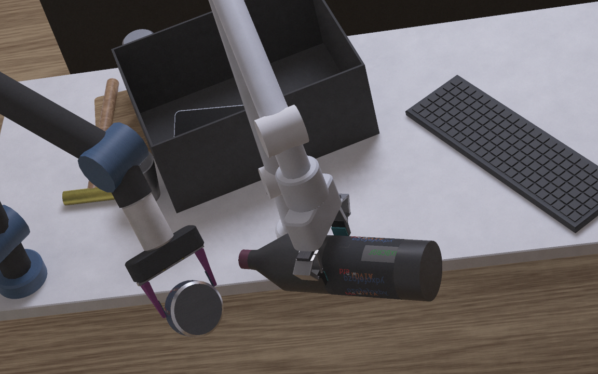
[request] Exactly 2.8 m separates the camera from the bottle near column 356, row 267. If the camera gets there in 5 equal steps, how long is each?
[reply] 0.56 m.
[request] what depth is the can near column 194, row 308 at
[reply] Around 2.9 m.
